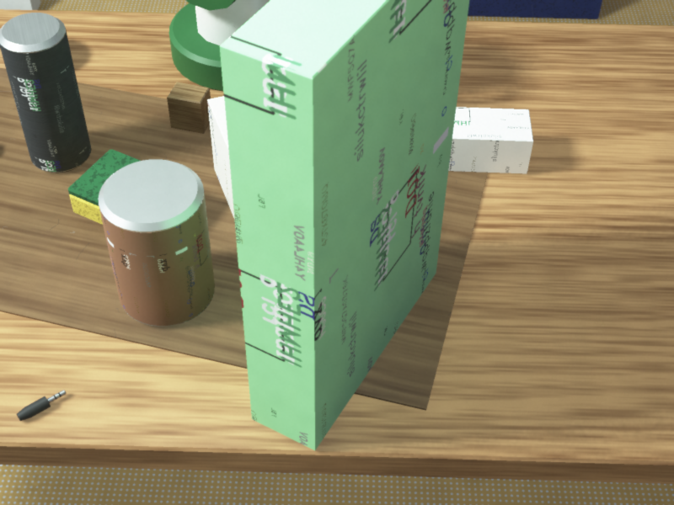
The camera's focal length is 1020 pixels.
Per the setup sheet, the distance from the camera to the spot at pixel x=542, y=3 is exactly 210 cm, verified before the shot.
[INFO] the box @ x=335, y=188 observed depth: 53.6 cm
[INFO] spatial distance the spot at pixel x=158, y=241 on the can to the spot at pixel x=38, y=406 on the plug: 14.3 cm
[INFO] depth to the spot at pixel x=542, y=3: 210 cm
